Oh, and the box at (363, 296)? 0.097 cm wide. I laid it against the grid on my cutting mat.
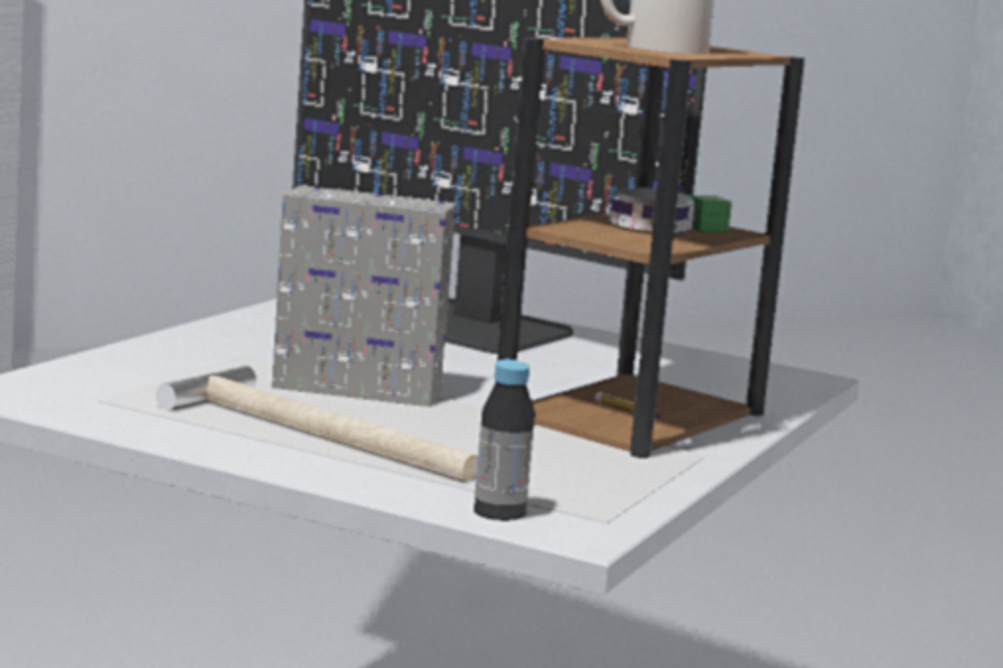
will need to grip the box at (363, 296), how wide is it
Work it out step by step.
0.097 cm can't be right, so I'll go by the picture.
Depth ≈ 177.9 cm
Endpoints: (279, 289), (448, 303)
Apparent size = √((448 - 279)² + (303 - 289)²) = 170 px
Focal length ≈ 1760 px
Actual size = depth × apparent size / focal length = 177.9 × 170 / 1760 = 17.2 cm
